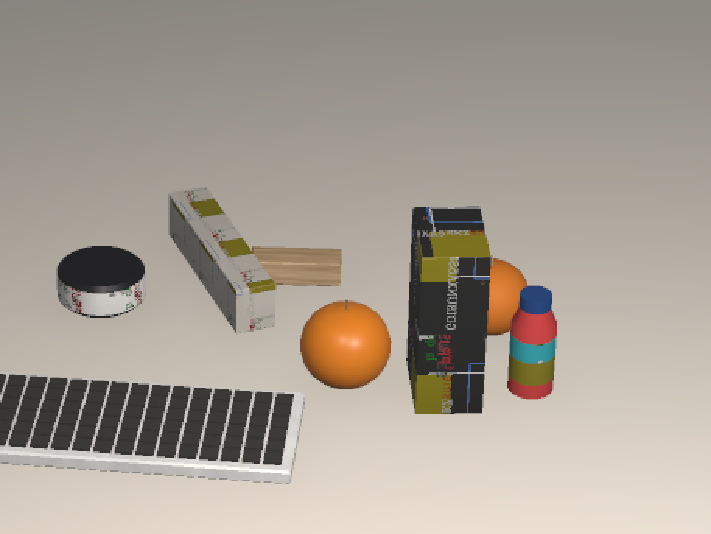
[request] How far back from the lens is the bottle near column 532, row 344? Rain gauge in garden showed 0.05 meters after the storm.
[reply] 2.87 meters or so.
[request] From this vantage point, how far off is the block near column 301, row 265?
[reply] The camera is 3.05 meters from the block near column 301, row 265.
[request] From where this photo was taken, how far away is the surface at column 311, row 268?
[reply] About 3.06 meters from the camera.
